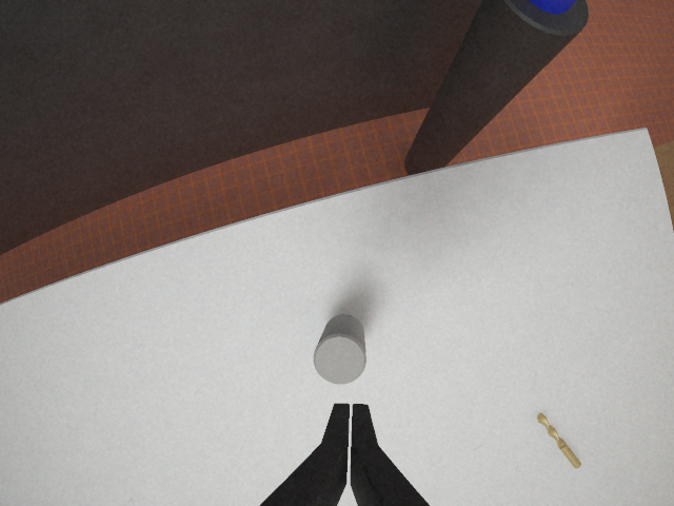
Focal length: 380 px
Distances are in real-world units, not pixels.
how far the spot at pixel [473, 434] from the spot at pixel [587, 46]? 120.3 centimetres
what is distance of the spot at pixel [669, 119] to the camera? 85.8 centimetres
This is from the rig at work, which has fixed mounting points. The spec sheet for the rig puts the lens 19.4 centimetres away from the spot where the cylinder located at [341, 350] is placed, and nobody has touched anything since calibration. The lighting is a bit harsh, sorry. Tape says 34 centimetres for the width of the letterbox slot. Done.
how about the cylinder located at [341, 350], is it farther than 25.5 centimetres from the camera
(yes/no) no
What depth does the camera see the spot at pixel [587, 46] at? 87.8 centimetres
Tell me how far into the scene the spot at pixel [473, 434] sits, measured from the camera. 25.6 centimetres
